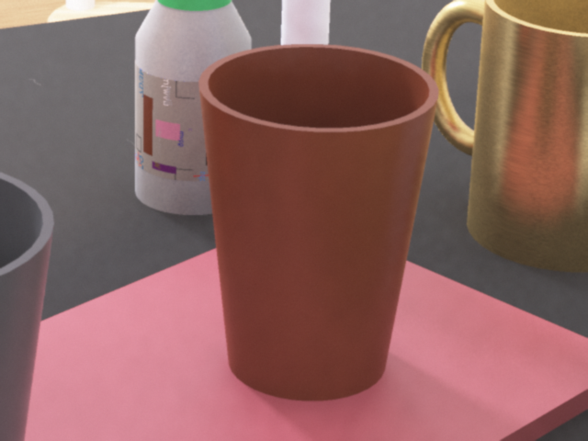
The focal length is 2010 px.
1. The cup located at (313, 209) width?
Approximately 66 millimeters
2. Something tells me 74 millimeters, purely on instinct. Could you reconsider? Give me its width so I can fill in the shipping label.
Approximately 66 millimeters
